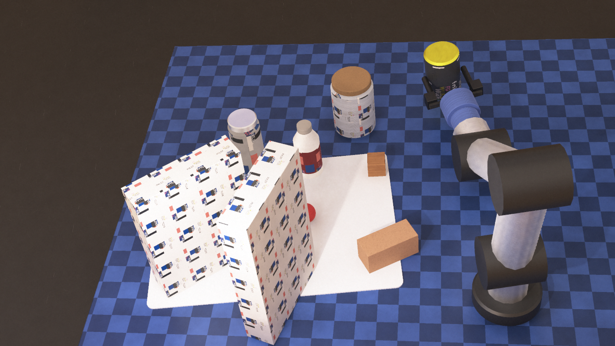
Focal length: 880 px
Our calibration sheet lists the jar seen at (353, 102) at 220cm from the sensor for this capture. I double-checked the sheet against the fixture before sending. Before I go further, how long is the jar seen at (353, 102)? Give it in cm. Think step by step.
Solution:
Depth = 220.0 cm (given)
Edge pixels: (350, 66), (355, 138)
Span in the image = √((355 − 350)² + (138 − 66)²) = 72 px
Physical span = depth × span in the image / focal length = 220.0 × 72 / 880 = 18.0 cm
